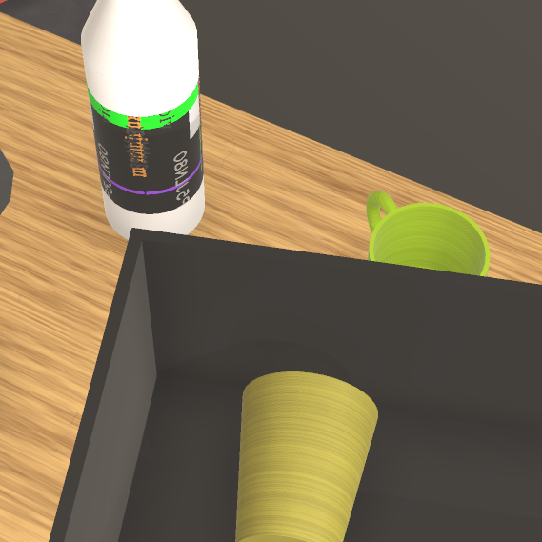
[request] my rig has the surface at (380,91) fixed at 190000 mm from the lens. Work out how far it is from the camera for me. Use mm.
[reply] Roughly 1362 mm. The 190000 mm figure must have the wrong number or unit.
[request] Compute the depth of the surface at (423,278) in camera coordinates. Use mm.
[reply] 848 mm, roughly.
